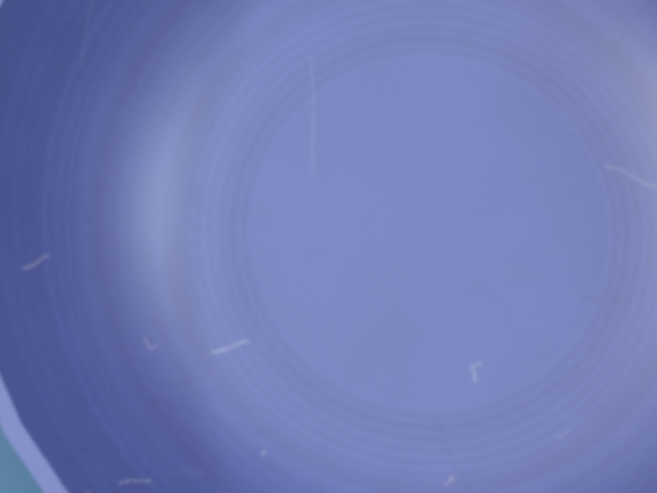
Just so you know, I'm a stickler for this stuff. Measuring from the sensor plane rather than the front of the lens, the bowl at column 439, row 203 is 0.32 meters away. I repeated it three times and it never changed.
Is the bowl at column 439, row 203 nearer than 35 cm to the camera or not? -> Yes.
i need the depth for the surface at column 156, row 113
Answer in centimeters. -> 31.5 cm.
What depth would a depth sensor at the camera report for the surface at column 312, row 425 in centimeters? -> 31.2 cm.
